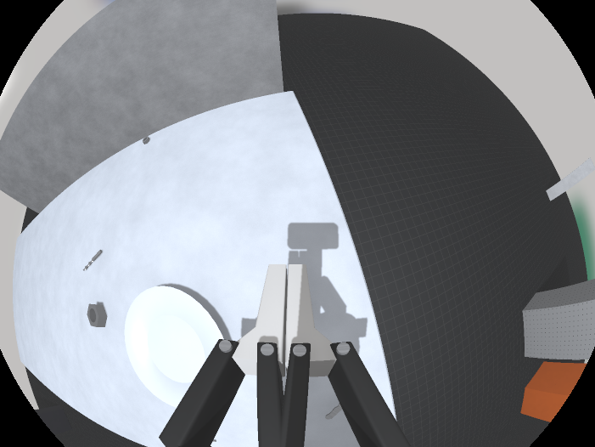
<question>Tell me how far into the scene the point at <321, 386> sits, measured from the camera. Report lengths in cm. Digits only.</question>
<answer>15.1</answer>
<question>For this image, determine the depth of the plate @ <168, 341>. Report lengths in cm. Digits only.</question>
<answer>16.1</answer>
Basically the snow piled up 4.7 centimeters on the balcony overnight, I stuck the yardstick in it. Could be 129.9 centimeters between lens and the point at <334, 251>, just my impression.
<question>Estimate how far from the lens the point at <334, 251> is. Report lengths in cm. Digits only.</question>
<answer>19.8</answer>
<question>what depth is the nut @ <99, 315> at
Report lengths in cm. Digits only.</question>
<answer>15.5</answer>
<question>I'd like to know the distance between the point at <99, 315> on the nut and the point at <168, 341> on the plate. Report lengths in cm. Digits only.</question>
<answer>12.5</answer>
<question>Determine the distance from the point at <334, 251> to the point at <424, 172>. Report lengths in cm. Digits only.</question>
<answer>111.7</answer>
